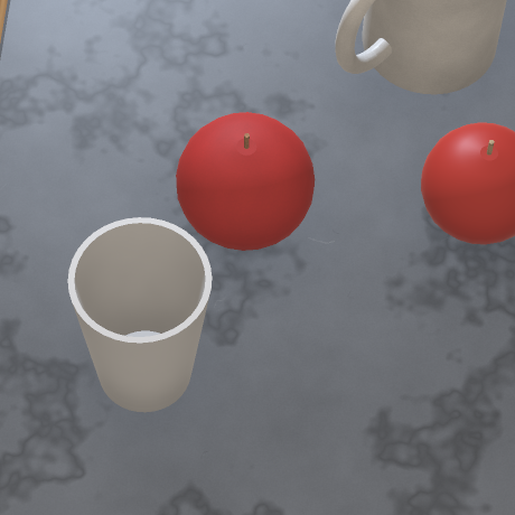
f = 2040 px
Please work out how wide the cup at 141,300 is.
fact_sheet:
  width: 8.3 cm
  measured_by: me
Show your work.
True size = 8.3 cm, as given
There's nothing to calculate: the width is 8.3 cm.
